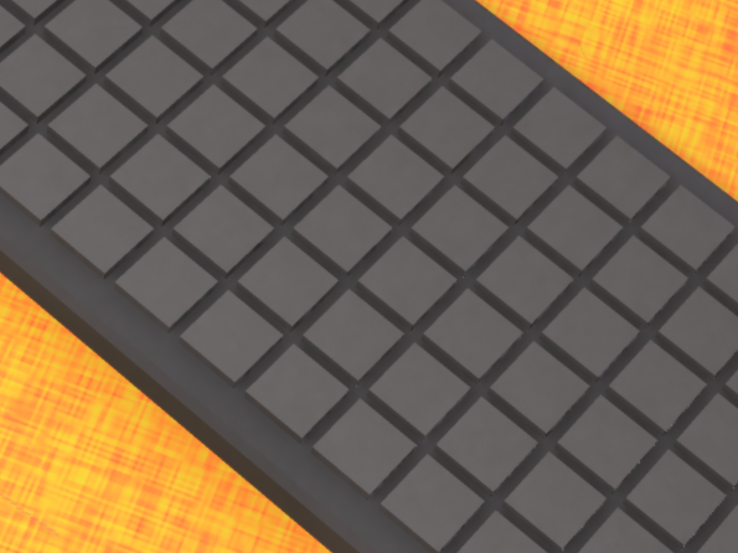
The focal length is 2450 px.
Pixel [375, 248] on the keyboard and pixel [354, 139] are 2.8 centimetres apart.
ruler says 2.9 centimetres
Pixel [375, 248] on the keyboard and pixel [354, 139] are 2.9 centimetres apart.
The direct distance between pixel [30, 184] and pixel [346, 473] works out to 10.1 centimetres.
